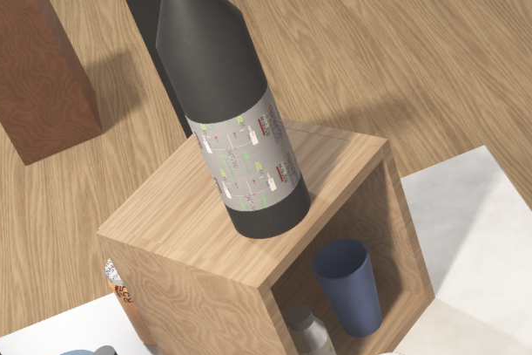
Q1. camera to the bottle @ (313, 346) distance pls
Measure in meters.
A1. Approx. 1.25 metres

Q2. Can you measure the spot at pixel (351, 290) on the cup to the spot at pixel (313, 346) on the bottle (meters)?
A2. Approx. 0.08 metres

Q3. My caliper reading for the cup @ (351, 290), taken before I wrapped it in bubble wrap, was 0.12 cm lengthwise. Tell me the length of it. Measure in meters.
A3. 0.12 cm can't be right. It looks like about 0.12 metres.

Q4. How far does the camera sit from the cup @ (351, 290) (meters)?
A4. Approx. 1.27 metres

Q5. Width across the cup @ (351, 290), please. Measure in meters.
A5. Approx. 0.06 metres

